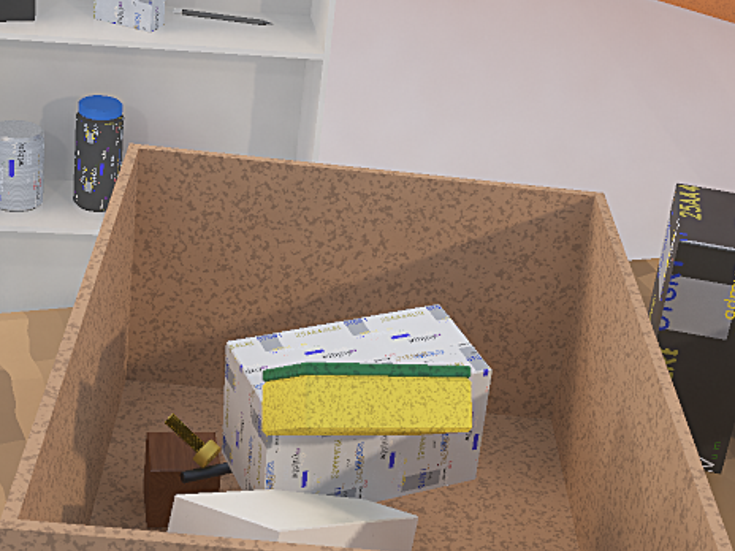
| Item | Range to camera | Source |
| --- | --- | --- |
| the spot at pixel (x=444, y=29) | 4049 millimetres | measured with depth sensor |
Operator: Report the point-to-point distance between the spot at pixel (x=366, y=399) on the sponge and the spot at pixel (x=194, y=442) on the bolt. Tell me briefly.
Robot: Straight line: 177 millimetres.
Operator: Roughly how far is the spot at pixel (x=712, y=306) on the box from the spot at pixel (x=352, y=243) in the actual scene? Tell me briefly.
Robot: Straight line: 230 millimetres.
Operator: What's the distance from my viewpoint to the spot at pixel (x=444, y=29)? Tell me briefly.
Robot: Depth: 4049 millimetres.
